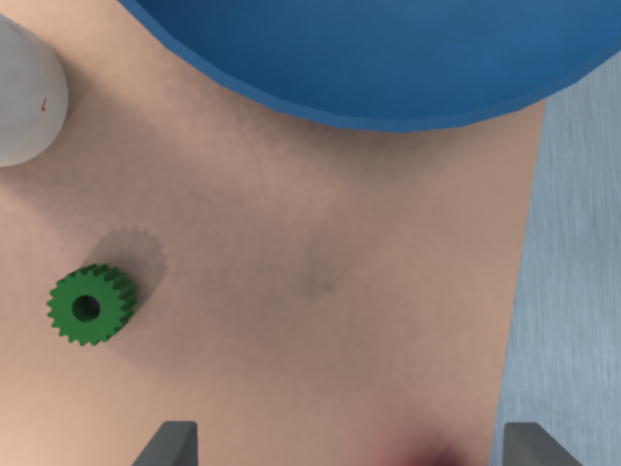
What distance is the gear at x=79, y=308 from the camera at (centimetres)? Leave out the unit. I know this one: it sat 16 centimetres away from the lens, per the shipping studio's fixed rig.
16
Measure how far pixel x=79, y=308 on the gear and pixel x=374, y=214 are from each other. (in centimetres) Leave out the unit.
9.4
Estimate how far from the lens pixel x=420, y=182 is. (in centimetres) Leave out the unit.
17
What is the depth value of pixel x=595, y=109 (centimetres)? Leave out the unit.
17.2
